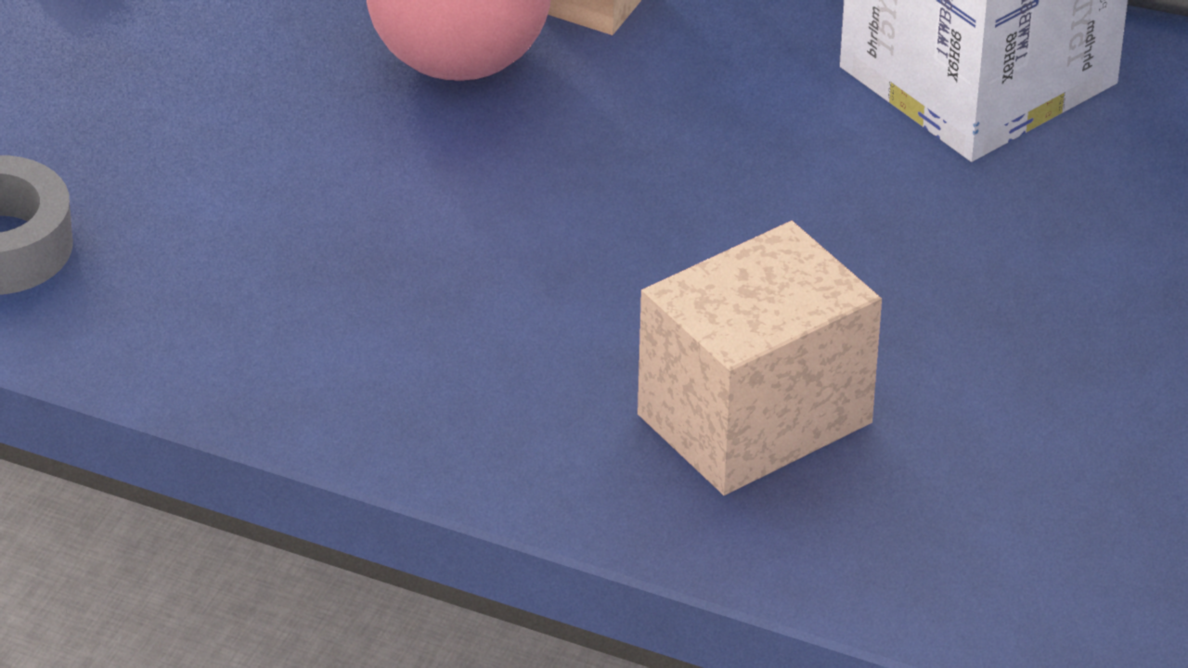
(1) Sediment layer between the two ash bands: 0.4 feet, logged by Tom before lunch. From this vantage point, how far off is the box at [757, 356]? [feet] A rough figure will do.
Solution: 5 feet.
